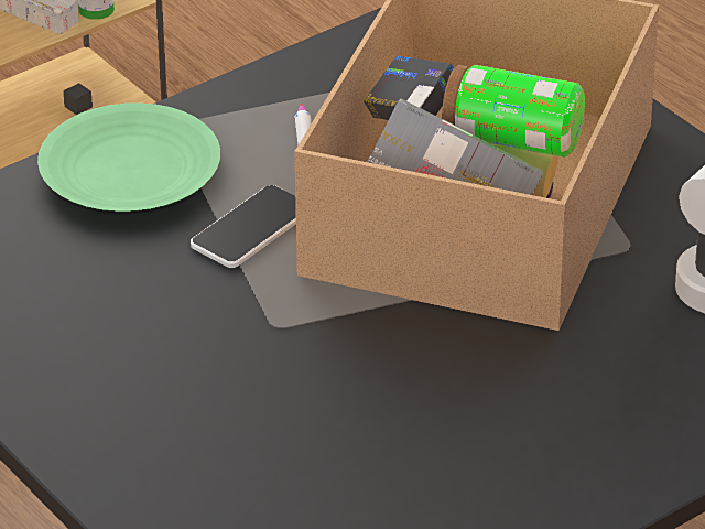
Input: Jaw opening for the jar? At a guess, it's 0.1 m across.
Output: 0.08 m.
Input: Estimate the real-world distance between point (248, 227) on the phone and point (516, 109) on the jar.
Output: 0.34 m.
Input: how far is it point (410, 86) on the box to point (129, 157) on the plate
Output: 0.36 m.
